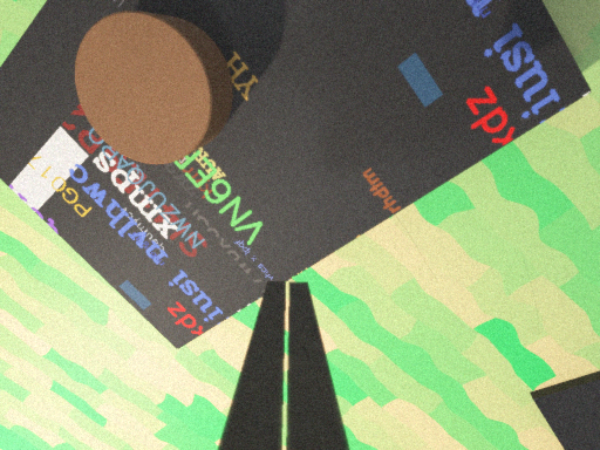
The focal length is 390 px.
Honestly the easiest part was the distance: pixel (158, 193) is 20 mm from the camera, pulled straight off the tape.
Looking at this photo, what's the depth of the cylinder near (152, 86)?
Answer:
About 15 centimetres
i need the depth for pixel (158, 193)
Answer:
It looks closer to 20 centimetres, so I'd double-check that 20 mm.
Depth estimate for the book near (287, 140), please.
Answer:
About 17.8 centimetres
